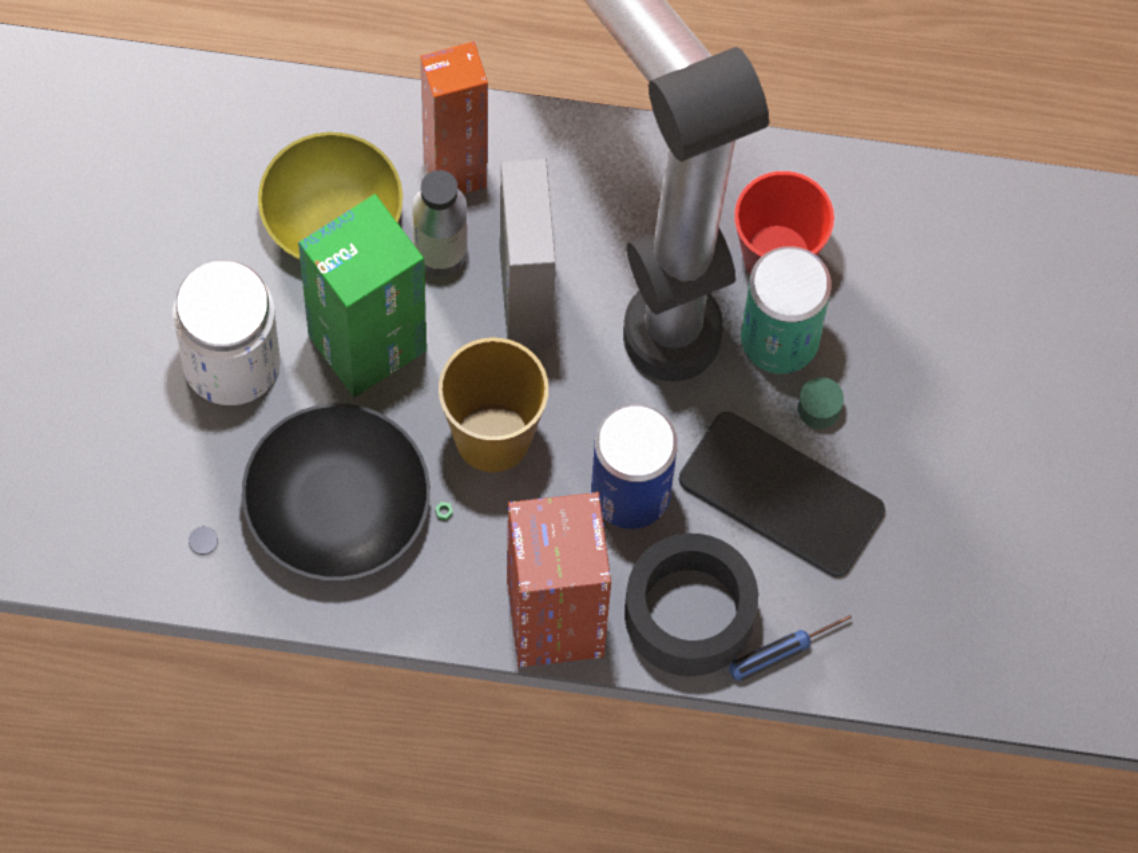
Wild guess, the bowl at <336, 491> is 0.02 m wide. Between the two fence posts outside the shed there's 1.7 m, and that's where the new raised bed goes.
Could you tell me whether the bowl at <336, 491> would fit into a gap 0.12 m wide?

No.

